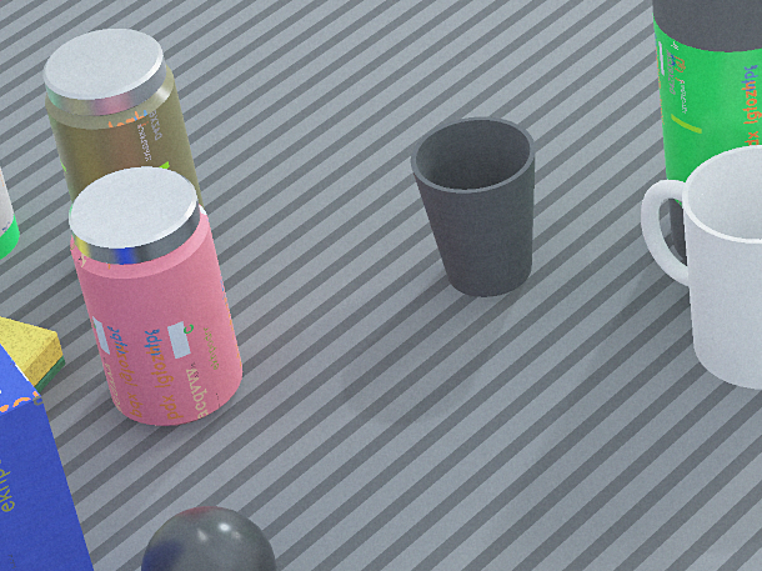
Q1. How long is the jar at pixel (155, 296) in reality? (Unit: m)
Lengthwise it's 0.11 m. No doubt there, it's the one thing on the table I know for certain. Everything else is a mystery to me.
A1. 0.11 m

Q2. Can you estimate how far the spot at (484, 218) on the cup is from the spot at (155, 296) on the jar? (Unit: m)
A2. roughly 0.15 m

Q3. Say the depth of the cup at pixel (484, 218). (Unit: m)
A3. roughly 1.08 m

